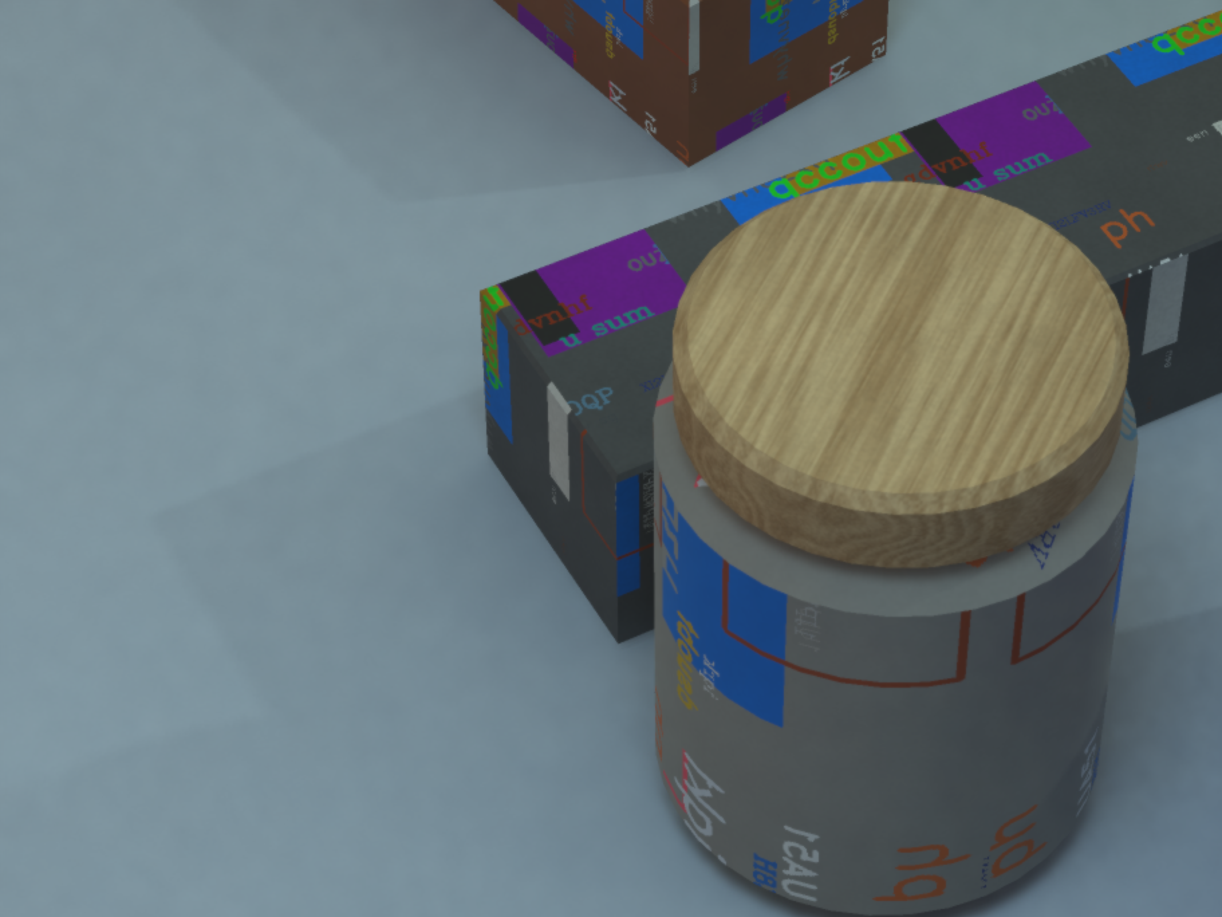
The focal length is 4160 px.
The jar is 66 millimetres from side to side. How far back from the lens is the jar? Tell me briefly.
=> 554 millimetres.
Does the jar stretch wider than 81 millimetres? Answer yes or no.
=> no
